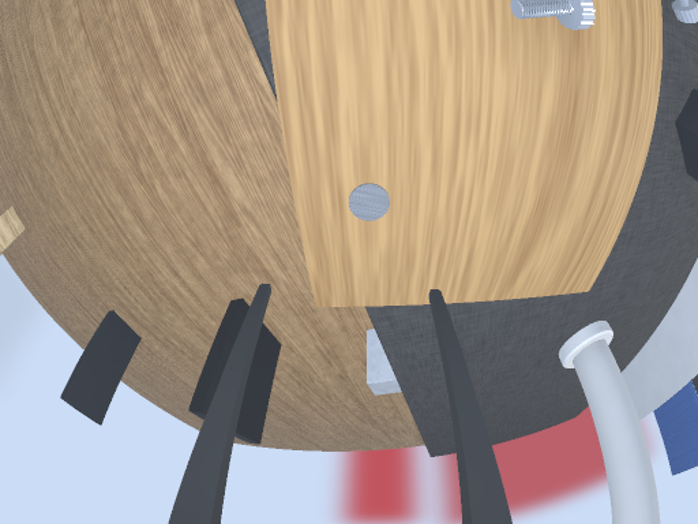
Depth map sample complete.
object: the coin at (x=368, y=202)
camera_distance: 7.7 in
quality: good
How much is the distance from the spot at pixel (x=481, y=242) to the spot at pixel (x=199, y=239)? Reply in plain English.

I get 56.7 in.

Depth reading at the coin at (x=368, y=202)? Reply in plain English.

The stated value is 7.7 in.

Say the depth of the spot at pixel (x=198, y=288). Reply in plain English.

The camera is 61.7 in from the spot at pixel (x=198, y=288).

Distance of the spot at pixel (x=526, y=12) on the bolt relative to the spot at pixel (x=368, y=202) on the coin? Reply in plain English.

6.8 in

